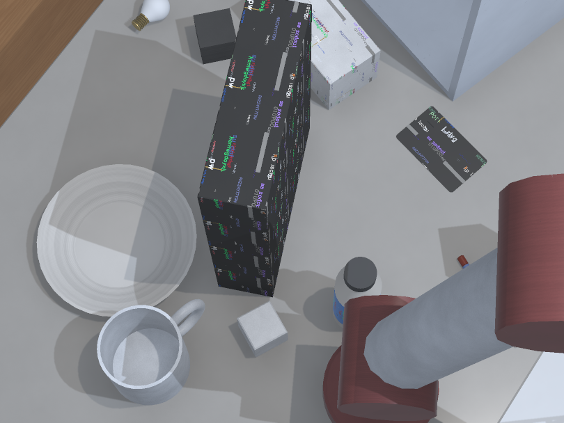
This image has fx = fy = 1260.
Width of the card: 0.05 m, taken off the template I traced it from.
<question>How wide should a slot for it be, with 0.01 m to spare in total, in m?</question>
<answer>0.06 m.</answer>
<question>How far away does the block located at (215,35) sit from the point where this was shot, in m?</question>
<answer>1.26 m.</answer>
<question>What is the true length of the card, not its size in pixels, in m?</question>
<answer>0.08 m.</answer>
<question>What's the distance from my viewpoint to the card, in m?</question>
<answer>1.26 m.</answer>
